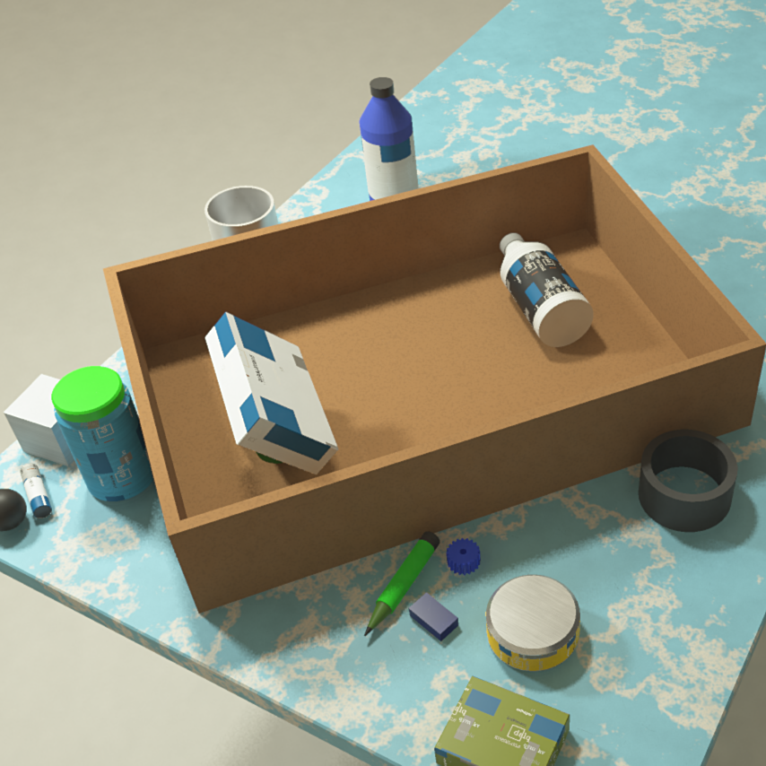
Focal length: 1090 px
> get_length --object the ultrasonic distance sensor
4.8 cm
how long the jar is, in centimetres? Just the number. 14.2
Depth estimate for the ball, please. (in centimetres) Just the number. 107.5
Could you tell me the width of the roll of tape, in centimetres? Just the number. 9.2
